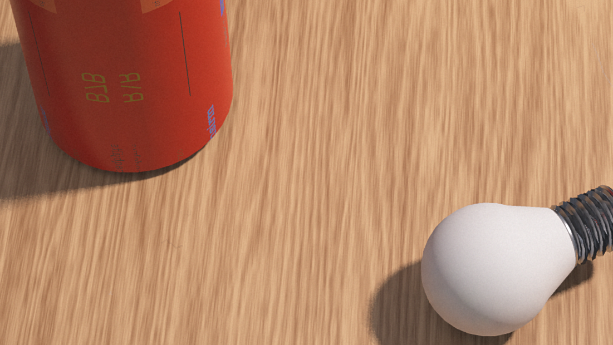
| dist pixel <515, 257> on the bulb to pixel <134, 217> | 16 centimetres. |
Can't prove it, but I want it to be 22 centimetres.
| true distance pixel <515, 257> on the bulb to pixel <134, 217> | 16 centimetres. |
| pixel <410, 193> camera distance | 68 centimetres. |
